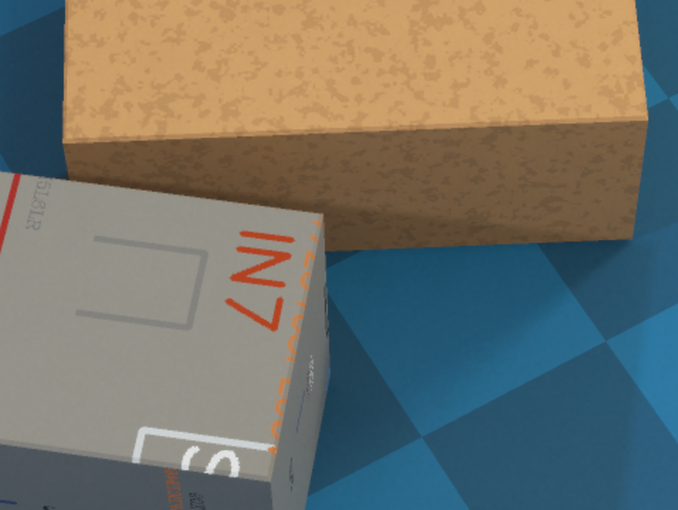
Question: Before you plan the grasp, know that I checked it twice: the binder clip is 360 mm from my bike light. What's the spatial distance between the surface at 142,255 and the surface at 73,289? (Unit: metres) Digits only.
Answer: 0.017

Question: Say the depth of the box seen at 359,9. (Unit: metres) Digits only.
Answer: 0.666

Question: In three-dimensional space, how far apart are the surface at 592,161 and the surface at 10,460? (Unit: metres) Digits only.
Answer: 0.158

